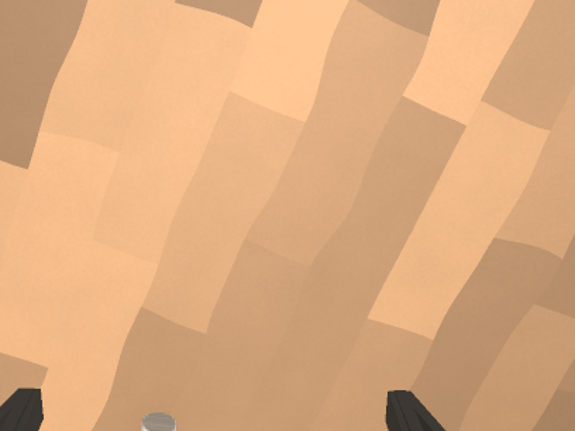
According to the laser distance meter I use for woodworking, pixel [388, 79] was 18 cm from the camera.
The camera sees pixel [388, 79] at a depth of 18 cm.
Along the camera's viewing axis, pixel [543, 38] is 18 cm out.
